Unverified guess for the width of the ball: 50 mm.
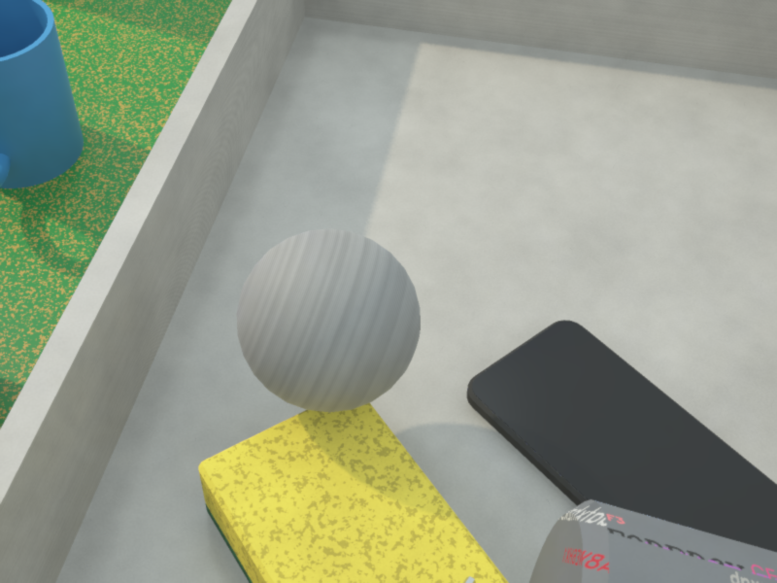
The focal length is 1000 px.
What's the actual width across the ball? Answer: About 70 mm
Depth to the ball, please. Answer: About 363 mm
